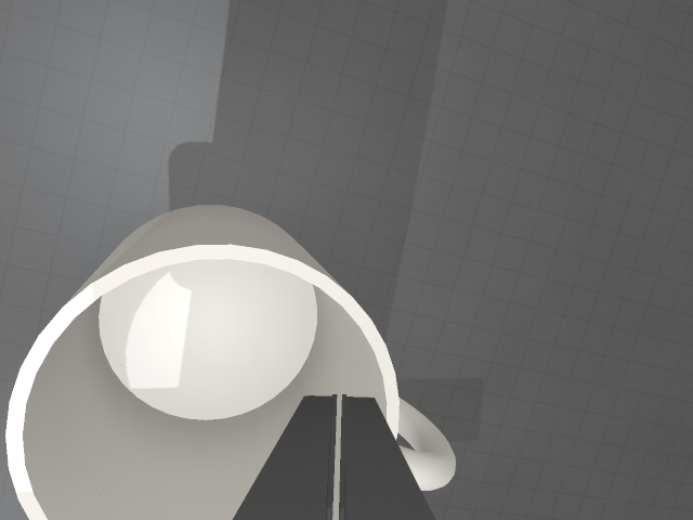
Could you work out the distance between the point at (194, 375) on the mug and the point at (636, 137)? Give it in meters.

0.198 metres.

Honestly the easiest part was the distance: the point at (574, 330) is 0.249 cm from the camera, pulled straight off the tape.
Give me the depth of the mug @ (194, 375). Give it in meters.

0.21 metres.

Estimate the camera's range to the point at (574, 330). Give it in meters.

It looks closer to 0.249 metres, so I'd double-check that 0.249 cm.

